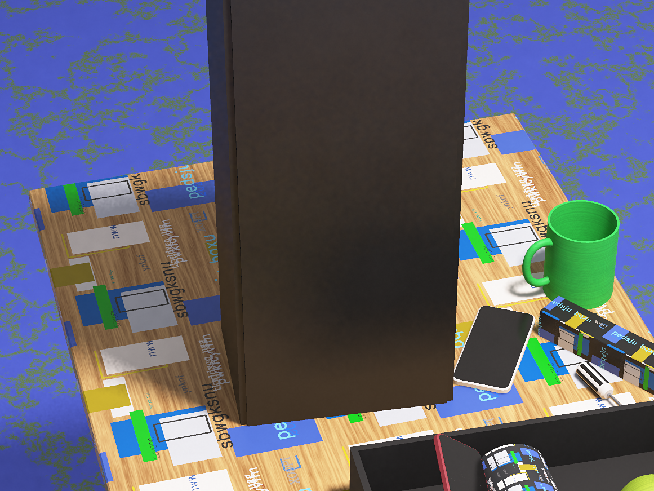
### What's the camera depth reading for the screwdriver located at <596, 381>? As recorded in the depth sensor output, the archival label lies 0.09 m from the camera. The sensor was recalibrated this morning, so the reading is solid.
roughly 2.43 m

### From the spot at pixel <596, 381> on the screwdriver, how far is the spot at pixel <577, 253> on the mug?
roughly 0.17 m

